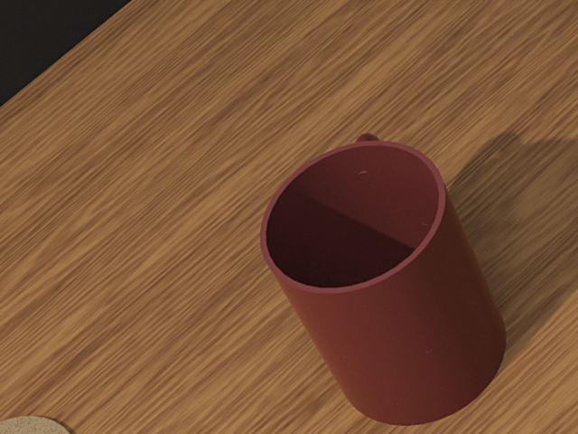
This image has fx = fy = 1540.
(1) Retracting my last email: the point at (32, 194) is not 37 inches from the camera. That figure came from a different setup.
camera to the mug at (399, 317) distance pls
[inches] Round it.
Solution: 28 inches
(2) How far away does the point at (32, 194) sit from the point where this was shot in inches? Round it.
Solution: 38 inches
